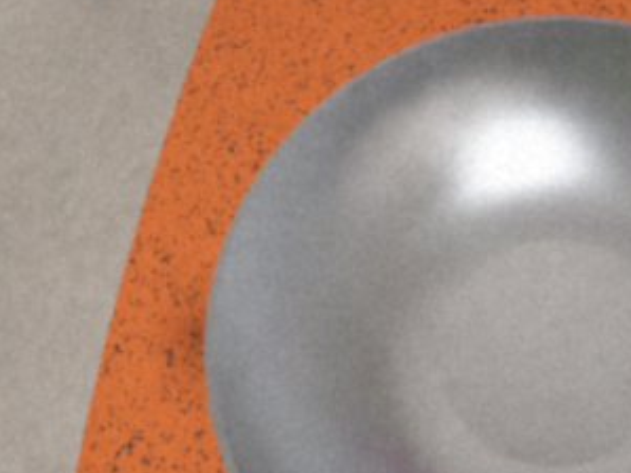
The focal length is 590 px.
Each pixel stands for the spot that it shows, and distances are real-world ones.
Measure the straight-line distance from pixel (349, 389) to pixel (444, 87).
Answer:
4.3 inches
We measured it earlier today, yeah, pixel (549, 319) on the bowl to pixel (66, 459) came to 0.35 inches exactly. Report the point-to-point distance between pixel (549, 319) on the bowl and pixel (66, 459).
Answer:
0.35 inches can't be right. It looks like about 55.5 inches.
